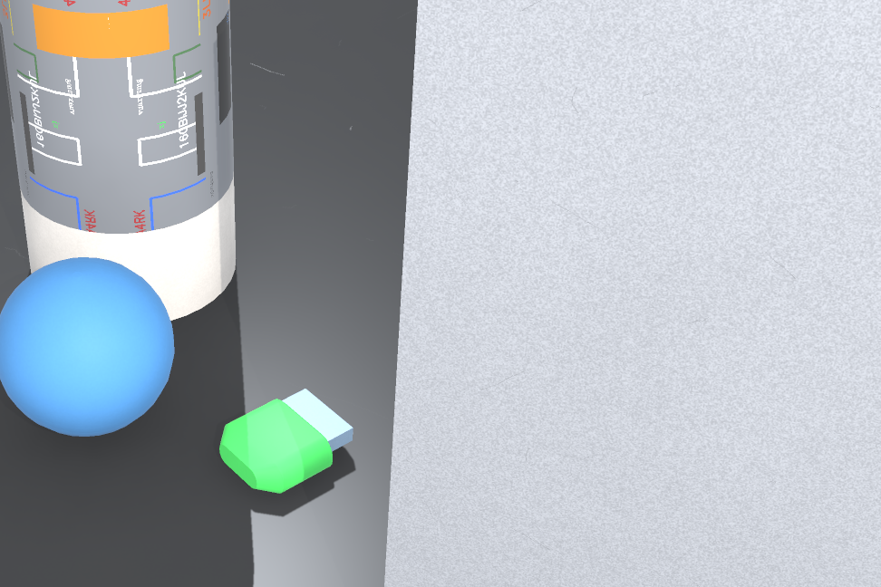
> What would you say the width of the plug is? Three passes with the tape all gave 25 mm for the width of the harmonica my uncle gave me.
38 mm
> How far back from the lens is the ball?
455 mm
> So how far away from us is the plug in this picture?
470 mm
